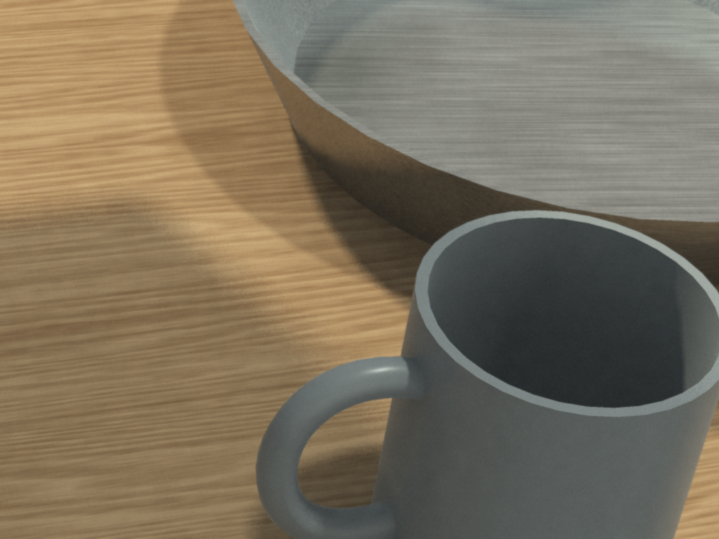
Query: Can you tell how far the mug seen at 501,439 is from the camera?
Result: 498 millimetres.
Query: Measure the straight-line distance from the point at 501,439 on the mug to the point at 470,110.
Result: 245 millimetres.
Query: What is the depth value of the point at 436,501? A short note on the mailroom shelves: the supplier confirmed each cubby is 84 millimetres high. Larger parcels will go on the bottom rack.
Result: 520 millimetres.
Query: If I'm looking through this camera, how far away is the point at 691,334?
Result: 539 millimetres.
